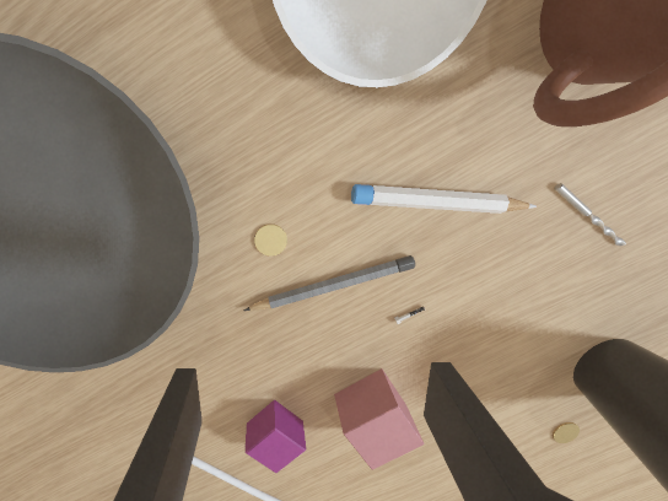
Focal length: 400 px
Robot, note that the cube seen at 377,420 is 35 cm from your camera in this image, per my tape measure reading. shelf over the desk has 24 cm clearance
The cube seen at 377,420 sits 35 cm from the camera.
